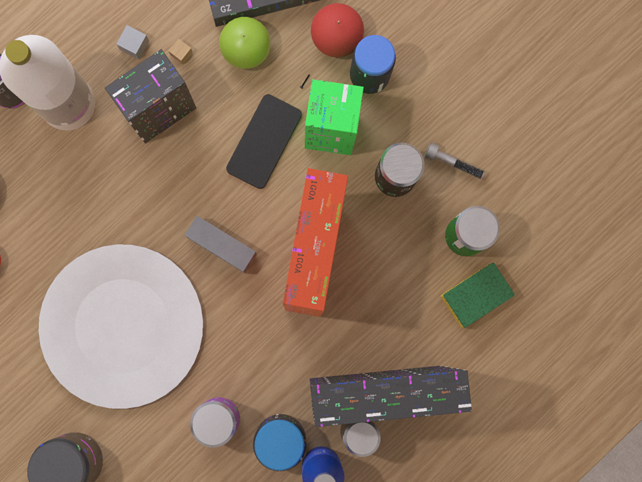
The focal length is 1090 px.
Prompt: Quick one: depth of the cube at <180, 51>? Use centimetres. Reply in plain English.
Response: Maybe 171 centimetres.

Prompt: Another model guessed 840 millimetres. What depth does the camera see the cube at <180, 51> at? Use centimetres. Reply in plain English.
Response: 171 centimetres.

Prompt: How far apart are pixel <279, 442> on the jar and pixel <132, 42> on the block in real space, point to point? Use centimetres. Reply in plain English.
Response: Around 66 centimetres.

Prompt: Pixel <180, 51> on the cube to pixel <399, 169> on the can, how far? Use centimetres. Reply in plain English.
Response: The distance is about 40 centimetres.

